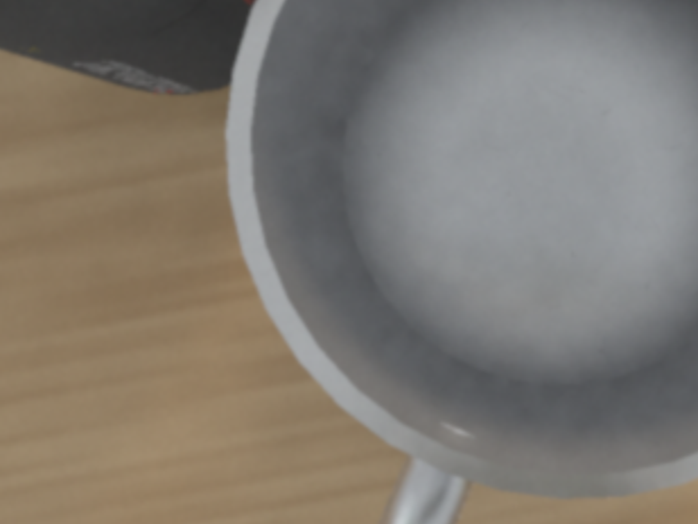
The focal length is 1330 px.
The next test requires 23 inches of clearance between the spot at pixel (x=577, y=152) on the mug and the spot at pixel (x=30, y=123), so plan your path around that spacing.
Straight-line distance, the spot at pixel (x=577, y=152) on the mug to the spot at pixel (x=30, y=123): 4.1 inches.
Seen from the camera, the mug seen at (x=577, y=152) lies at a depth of 9.6 inches.
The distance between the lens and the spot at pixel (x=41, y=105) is 10.2 inches.
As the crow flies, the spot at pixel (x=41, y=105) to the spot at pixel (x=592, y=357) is 4.5 inches.
